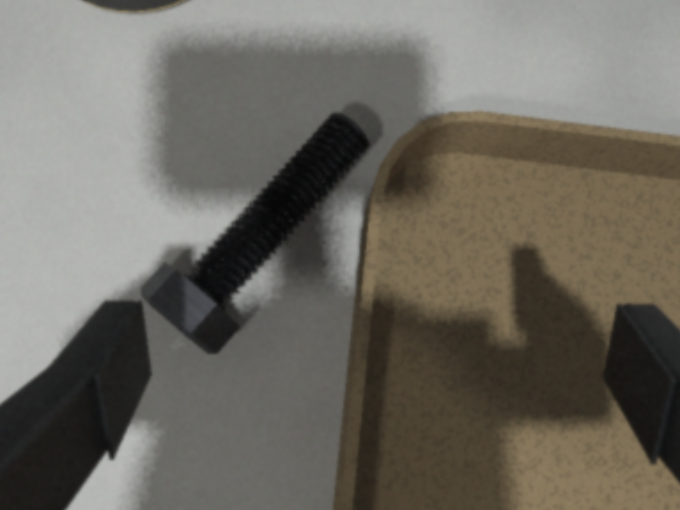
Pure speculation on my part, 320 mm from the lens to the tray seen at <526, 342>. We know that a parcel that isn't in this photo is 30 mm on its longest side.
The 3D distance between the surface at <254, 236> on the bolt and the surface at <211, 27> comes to 80 mm.
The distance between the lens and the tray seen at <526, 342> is 207 mm.
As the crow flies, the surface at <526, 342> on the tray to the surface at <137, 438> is 117 mm.
